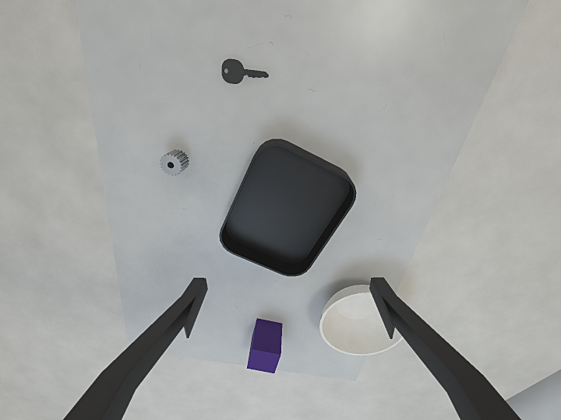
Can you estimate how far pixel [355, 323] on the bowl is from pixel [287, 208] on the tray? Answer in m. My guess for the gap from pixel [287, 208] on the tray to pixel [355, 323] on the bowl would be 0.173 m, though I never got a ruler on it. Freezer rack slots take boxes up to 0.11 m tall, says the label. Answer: roughly 0.193 m
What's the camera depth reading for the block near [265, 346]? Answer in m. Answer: roughly 0.329 m
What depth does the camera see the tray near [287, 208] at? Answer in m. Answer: roughly 0.287 m
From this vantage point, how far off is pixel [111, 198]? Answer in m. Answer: roughly 0.294 m
